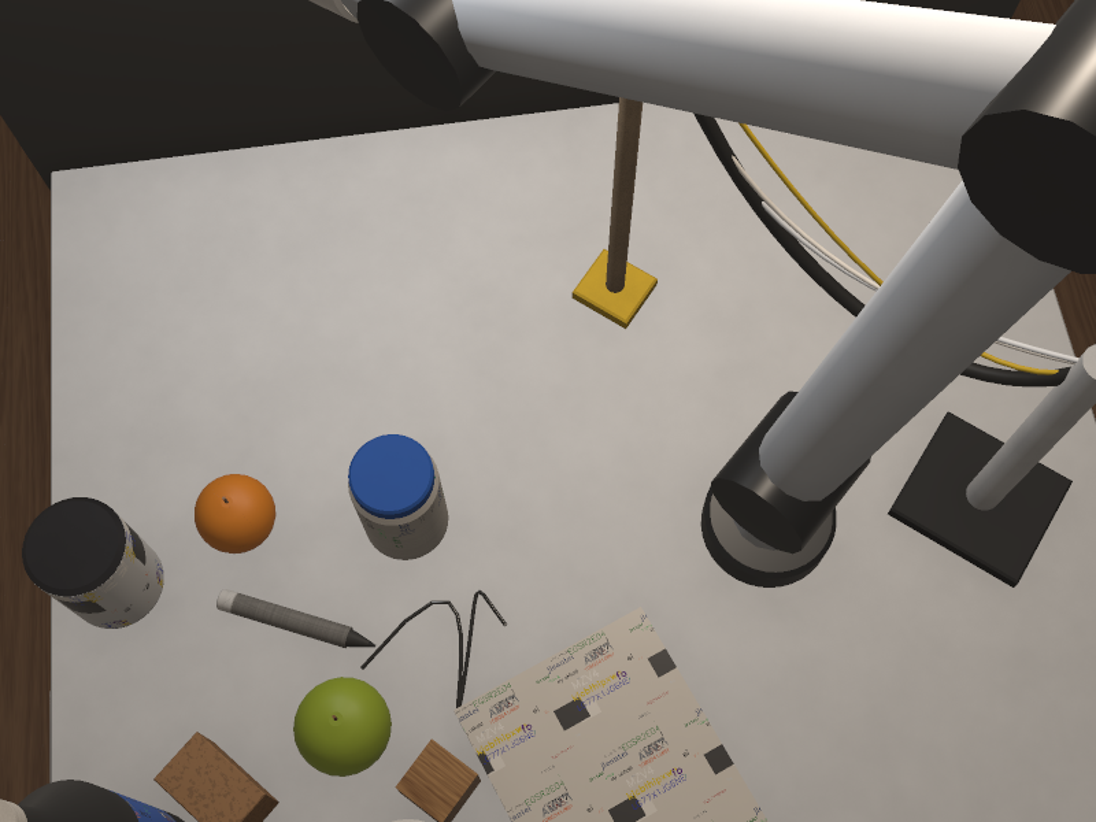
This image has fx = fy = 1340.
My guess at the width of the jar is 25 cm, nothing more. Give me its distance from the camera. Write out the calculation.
True span: about 6.5 cm
Edges: (356, 507), (442, 486)
Apparent span = sqrt((442 - 356)^2 + (507 - 486)^2) = 89 px
Distance from the camera = focal length * true span / apparent span = 1340 * 6.5 / 89 = 97.9 cm
